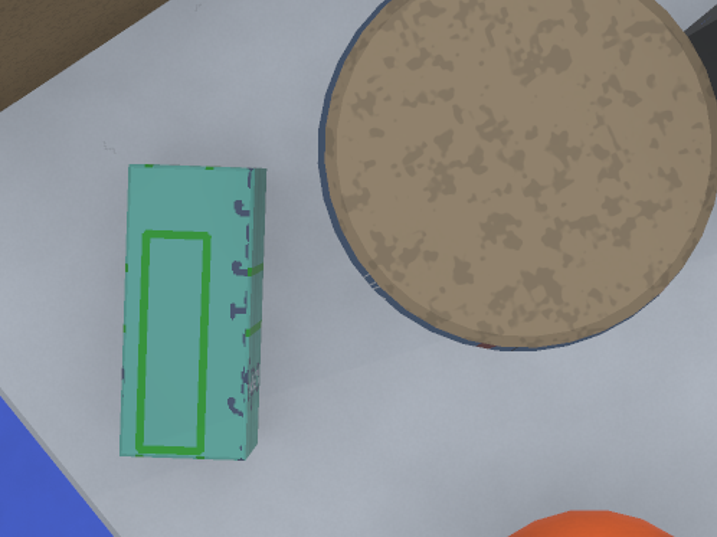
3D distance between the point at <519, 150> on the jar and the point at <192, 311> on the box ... 15 cm
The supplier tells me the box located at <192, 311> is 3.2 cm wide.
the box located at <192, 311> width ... 3.2 cm
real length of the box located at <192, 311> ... 6.7 cm
